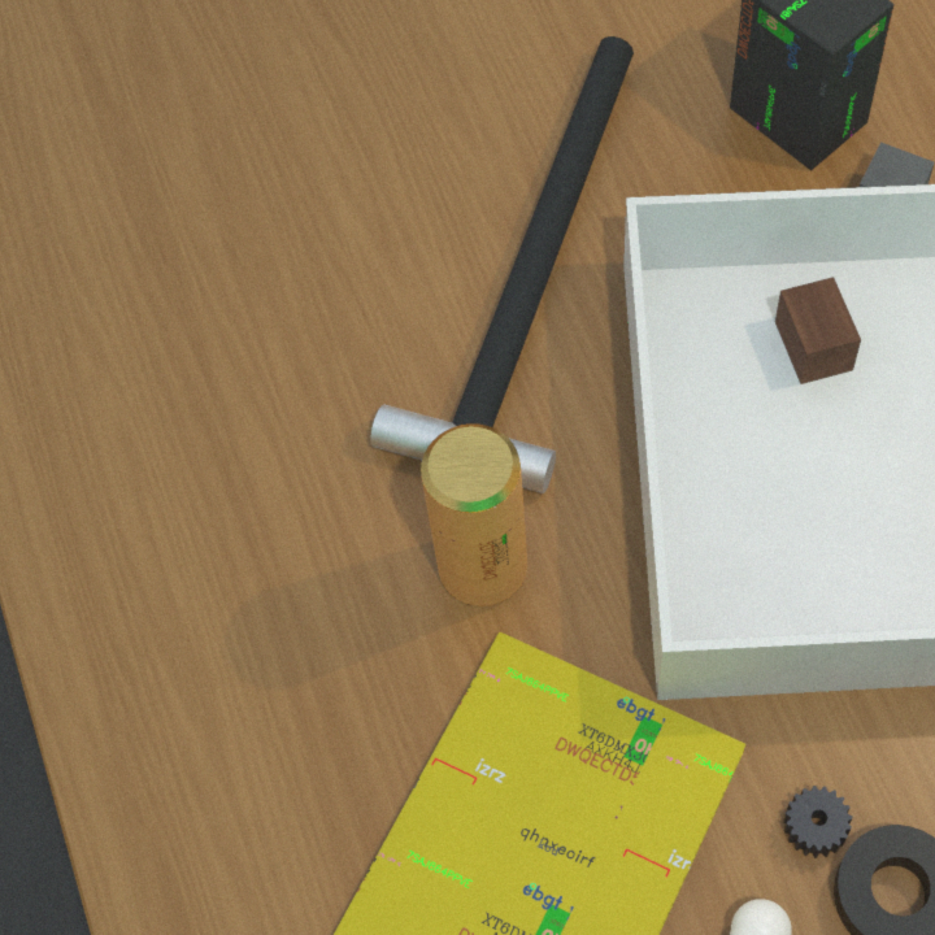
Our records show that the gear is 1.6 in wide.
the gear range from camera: 44.4 in
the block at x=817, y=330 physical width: 2.1 in
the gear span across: 1.6 in
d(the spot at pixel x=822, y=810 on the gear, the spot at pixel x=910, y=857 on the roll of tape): 2.4 in
